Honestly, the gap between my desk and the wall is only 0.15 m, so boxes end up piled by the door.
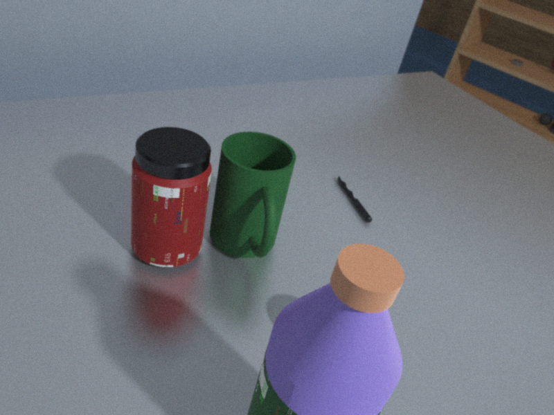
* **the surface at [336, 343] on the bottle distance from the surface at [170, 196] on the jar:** 0.213 m
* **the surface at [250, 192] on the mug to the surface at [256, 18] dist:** 0.511 m
